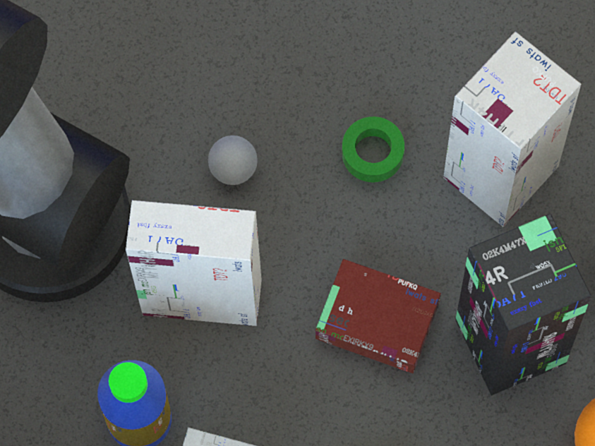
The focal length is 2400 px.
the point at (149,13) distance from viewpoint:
2.2 meters.
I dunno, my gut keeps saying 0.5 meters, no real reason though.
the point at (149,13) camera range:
2.2 meters.
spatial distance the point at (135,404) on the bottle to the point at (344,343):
0.2 meters.
